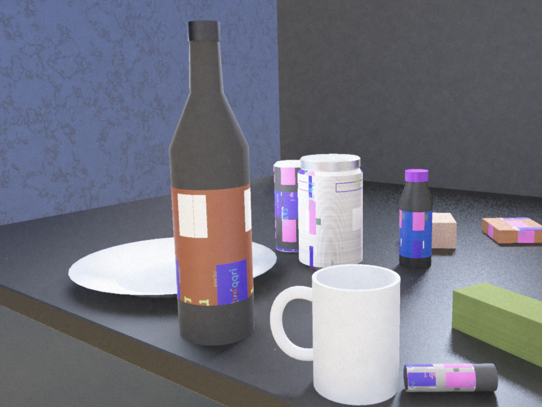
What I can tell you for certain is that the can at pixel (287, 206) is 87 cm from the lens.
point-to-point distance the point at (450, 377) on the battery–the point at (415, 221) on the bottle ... 34 cm
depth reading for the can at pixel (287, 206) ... 87 cm
